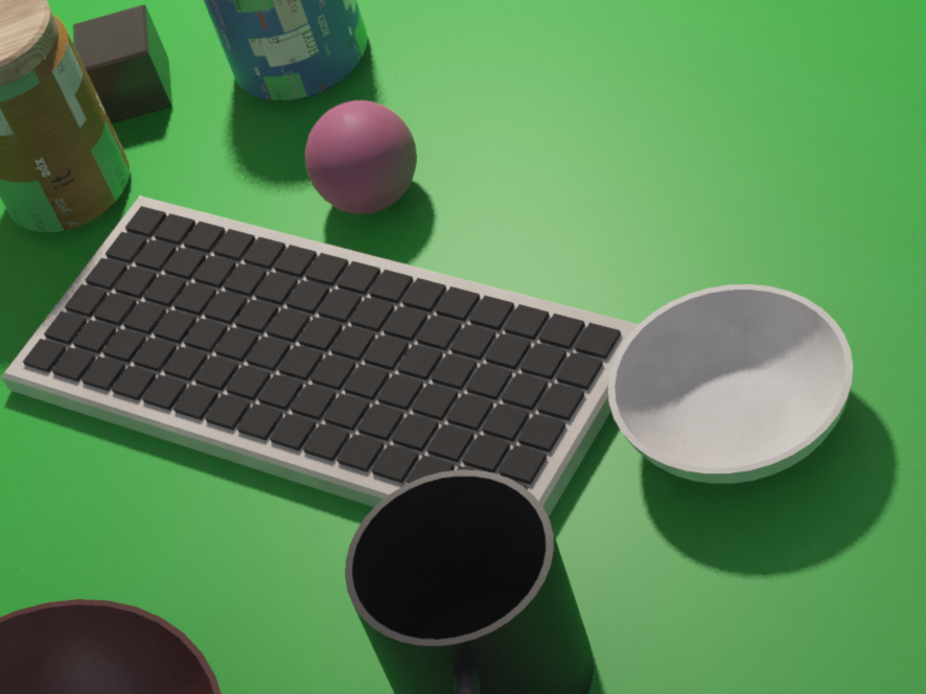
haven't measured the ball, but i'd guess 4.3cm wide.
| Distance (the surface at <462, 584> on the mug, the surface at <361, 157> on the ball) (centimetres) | 24.9 |
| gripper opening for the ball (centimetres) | 5.5 |
